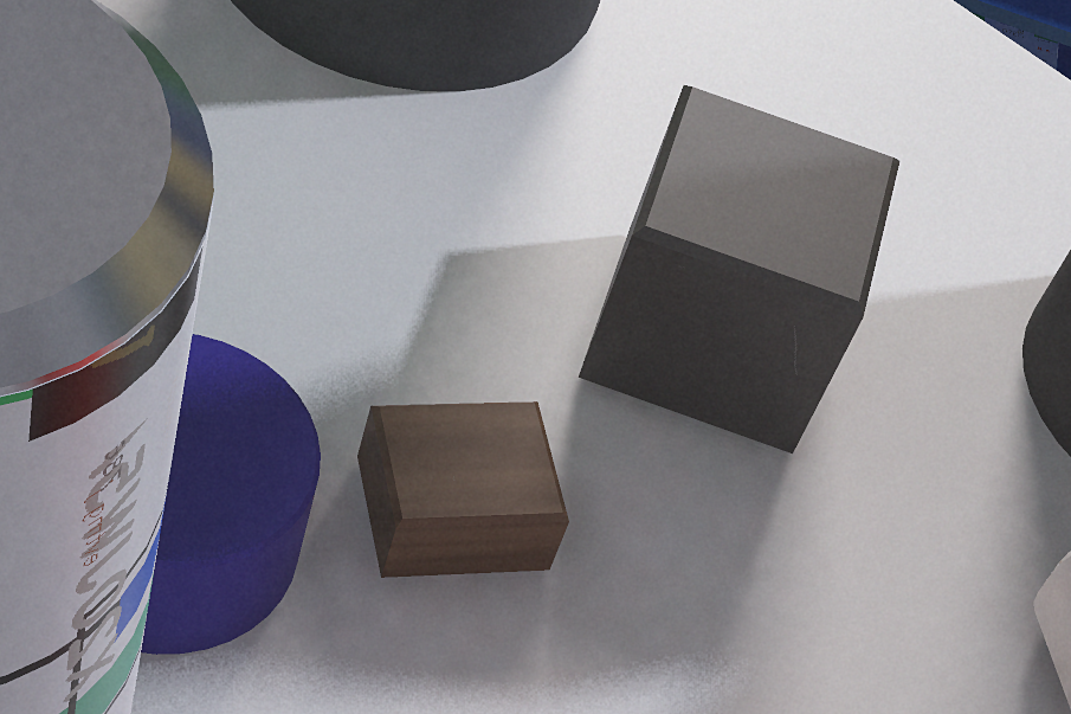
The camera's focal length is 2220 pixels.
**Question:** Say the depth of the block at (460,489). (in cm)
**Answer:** Measured from the camera, the block at (460,489) is 32.2 centimetres away.

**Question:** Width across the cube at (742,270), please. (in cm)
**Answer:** The physical width of the cube at (742,270) comes out to 3.7 centimetres.

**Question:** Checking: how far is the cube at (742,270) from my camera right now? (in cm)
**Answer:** The camera sees the cube at (742,270) at a depth of 33.1 centimetres.

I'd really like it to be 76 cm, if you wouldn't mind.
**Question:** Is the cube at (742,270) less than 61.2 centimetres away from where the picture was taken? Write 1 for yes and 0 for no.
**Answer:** 1

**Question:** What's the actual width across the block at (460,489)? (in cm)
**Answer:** The width across the block at (460,489) works out to 2.9 centimetres.

